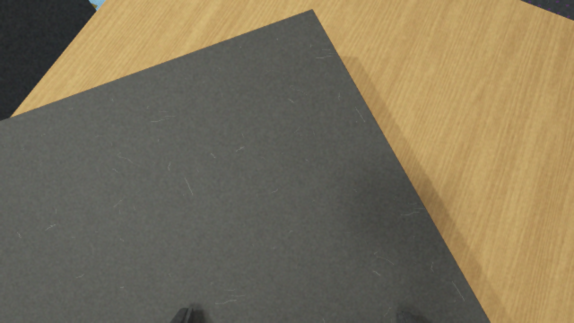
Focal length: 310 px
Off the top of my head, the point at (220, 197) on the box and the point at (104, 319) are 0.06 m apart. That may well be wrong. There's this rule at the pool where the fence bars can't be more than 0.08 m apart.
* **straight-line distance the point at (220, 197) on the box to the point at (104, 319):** 0.07 m
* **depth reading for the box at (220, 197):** 0.15 m
